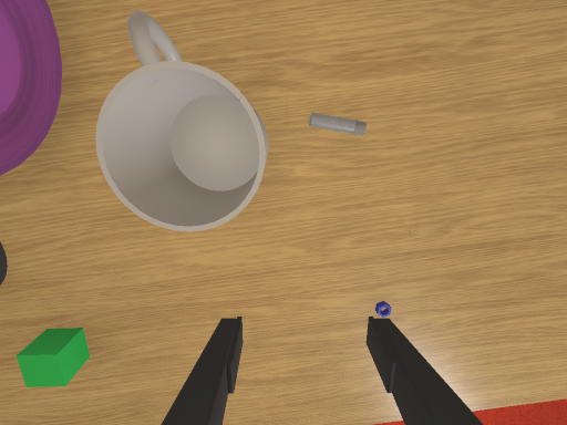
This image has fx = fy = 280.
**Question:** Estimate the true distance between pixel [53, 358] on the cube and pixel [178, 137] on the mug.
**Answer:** about 8.5 inches

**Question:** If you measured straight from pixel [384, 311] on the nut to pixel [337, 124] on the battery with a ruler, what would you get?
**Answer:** about 7.3 inches

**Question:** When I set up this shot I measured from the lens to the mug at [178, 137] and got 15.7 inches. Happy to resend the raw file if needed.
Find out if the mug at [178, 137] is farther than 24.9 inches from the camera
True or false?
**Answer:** false

